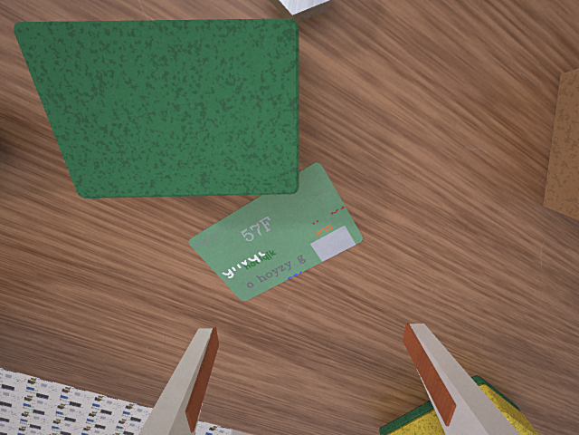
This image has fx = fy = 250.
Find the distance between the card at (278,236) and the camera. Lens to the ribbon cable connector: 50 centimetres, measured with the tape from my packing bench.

Approximately 14.2 centimetres.

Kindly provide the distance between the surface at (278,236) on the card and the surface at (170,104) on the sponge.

I get 8.3 centimetres.

